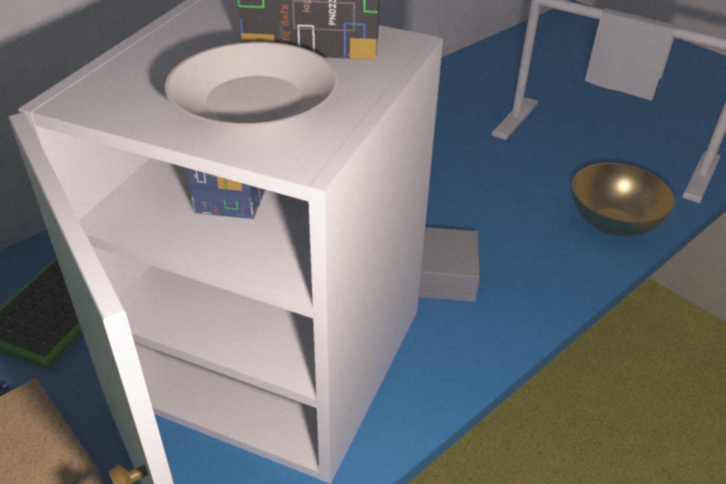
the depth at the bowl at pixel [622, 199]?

1.244 m

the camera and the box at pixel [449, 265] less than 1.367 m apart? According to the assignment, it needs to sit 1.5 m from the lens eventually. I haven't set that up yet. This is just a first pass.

yes

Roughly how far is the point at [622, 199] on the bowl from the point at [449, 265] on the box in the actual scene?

0.386 m

